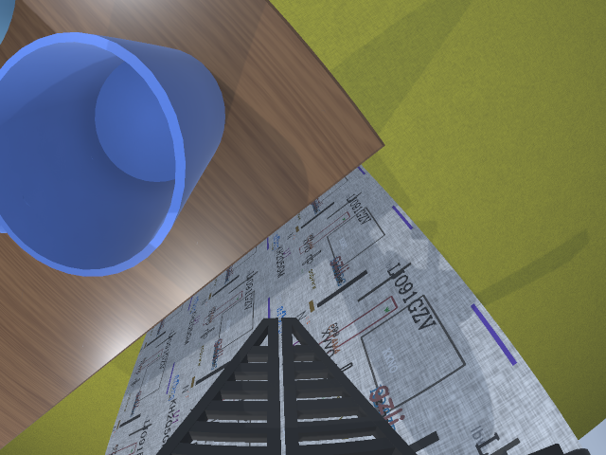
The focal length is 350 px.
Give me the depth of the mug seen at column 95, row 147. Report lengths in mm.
178 mm
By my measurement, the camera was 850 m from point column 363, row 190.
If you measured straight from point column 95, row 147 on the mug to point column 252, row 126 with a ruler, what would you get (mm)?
94 mm
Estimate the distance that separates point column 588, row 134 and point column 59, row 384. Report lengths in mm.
1699 mm
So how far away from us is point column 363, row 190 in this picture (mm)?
It looks closer to 847 mm, so I'd double-check that 850 m.
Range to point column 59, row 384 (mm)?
276 mm
